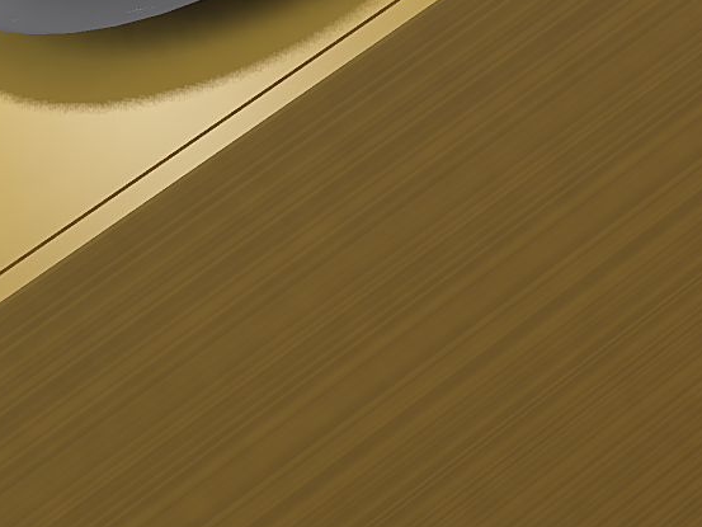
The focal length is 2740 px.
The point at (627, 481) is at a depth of 99.3 centimeters.
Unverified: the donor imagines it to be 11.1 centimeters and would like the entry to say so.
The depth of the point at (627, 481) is 99.3 centimeters.
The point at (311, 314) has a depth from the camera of 88.9 centimeters.
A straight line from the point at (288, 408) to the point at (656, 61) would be 17.1 centimeters long.
